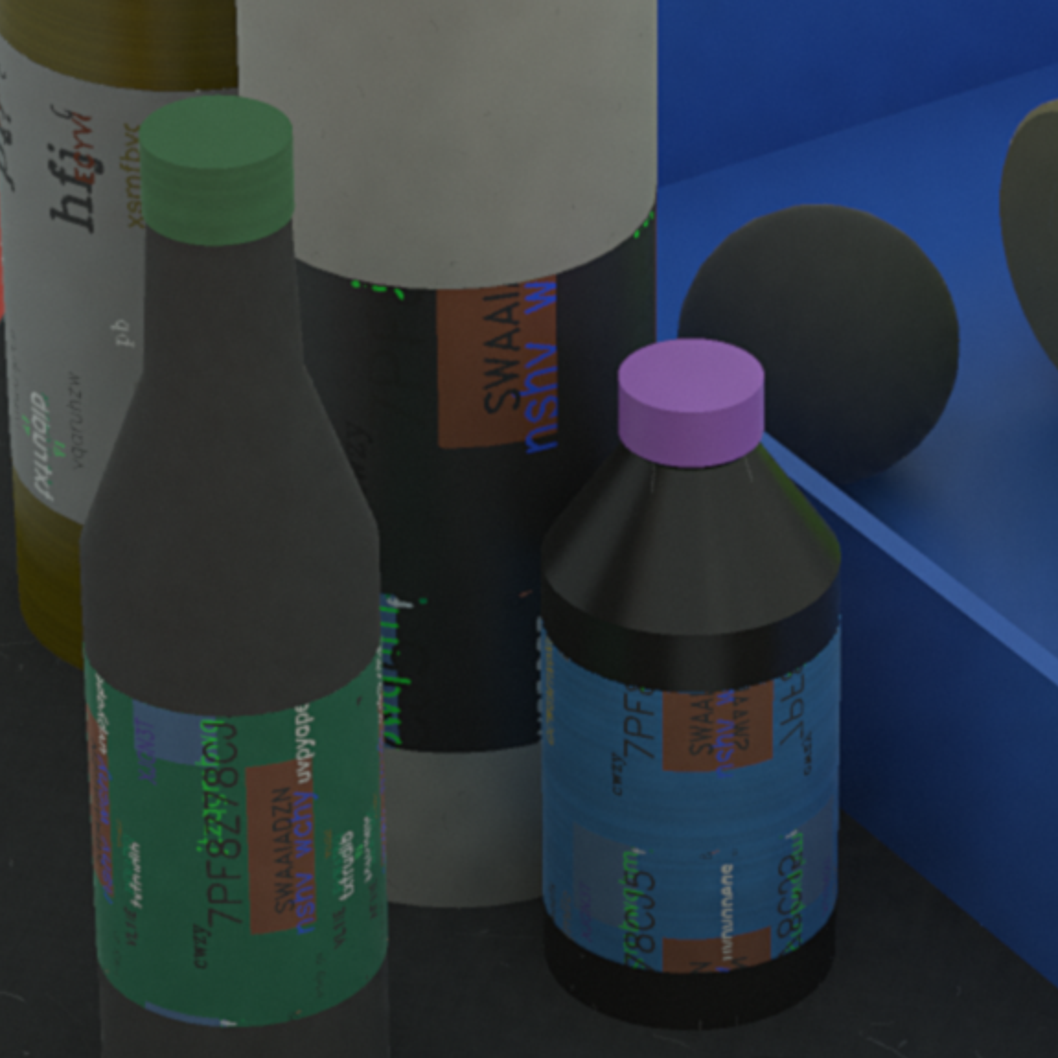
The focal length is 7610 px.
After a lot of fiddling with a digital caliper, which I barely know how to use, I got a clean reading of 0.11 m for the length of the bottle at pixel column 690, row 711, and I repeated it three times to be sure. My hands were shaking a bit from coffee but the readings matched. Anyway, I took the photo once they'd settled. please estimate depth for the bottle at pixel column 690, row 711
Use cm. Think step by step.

Actual size ≈ 11.0 cm (given)
Edges: (690, 339), (690, 1029)
Size in pixels = 1029 − 339 = 690 px
Depth = focal length × actual size ÷ size in pixels = 7610 × 11.0 ÷ 690 = 121.3 cm
